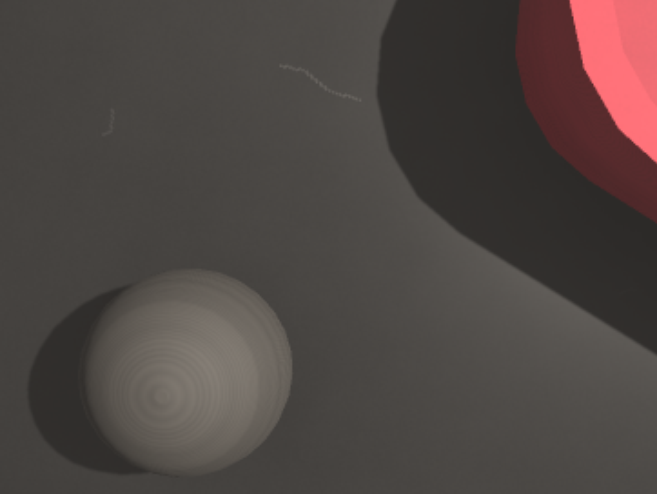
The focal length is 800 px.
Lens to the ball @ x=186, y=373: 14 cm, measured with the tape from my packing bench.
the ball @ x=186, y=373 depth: 14 cm
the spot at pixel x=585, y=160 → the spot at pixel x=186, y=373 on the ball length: 9 cm
